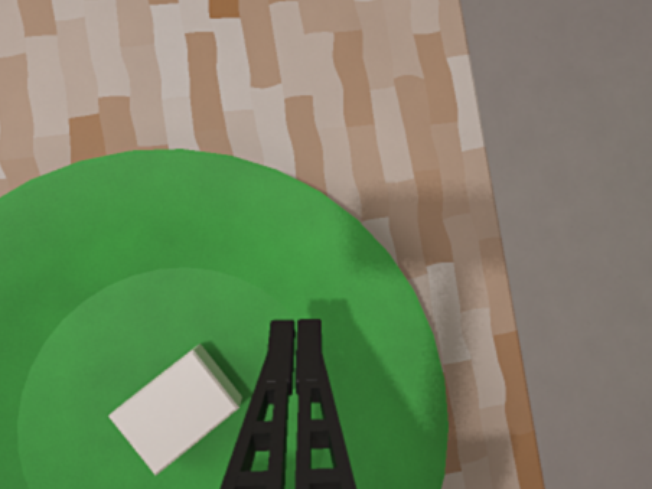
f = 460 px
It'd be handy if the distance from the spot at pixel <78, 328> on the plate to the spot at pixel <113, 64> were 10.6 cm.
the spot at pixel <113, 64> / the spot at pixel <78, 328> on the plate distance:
11.9 cm
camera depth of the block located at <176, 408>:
18.5 cm
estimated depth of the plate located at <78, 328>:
20 cm
